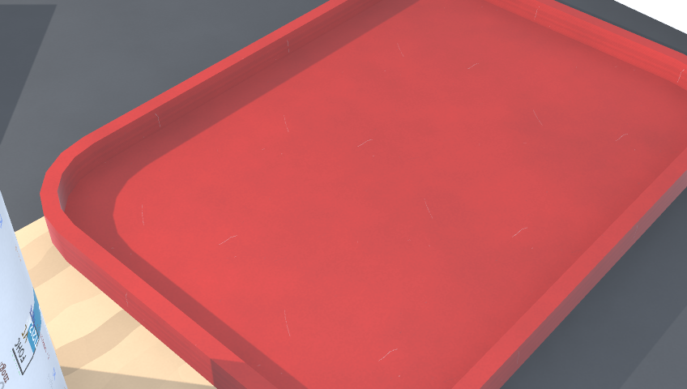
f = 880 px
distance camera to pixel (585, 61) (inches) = 16
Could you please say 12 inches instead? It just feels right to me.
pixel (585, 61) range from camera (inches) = 16
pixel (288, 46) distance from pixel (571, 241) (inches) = 6
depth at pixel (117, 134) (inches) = 14
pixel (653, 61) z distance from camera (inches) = 16
